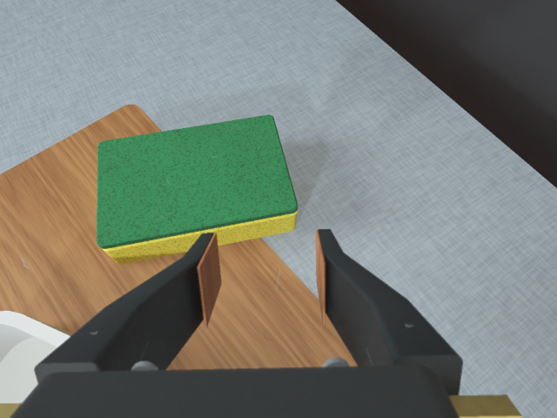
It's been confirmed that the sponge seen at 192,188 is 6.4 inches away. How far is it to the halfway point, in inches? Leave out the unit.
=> 3.2
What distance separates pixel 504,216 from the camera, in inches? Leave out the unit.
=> 7.3
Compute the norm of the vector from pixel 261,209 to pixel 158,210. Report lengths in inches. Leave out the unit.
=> 1.7
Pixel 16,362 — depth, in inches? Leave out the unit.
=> 5.8
